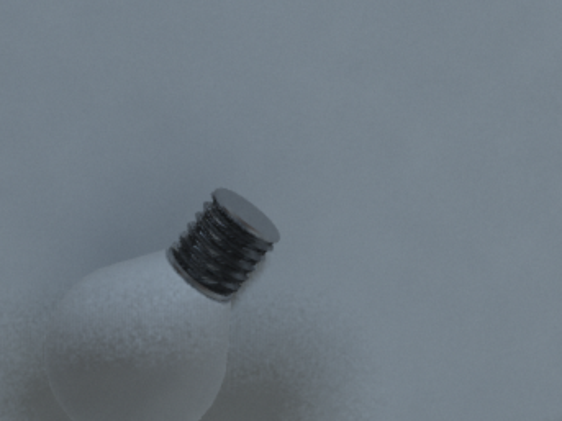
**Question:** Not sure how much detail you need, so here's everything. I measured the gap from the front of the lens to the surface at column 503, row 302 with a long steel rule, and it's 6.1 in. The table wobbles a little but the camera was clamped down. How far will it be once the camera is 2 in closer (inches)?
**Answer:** 4.1 in

